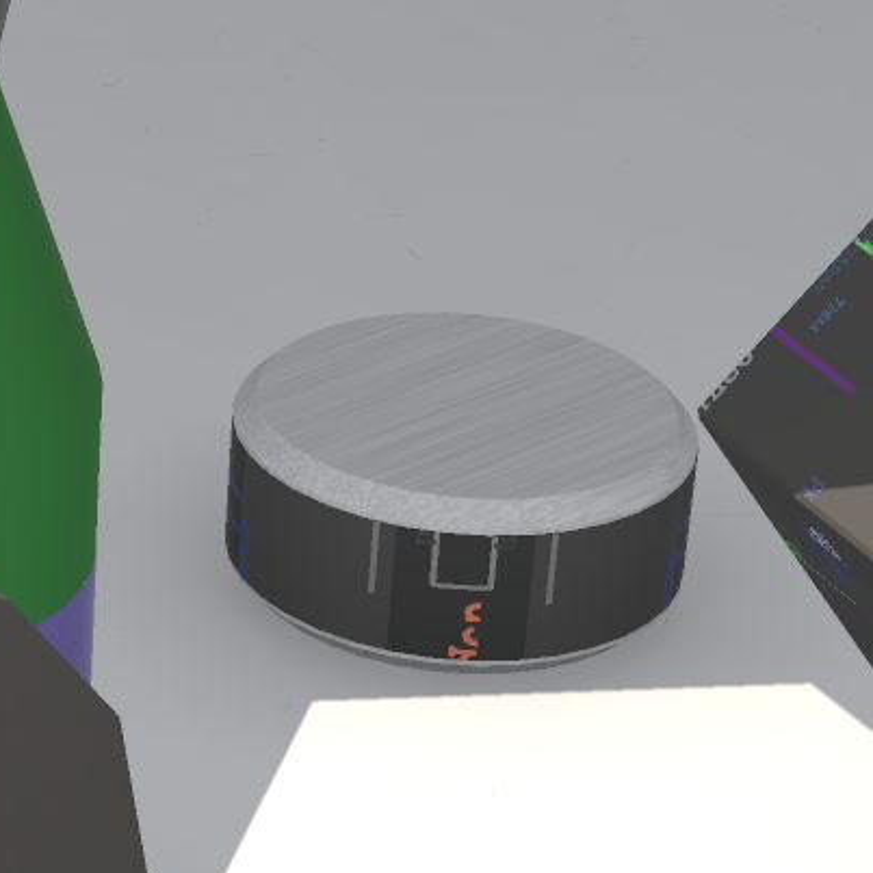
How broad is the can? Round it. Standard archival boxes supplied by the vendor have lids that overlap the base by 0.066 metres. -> 0.08 metres.
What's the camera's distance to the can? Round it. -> 0.67 metres.
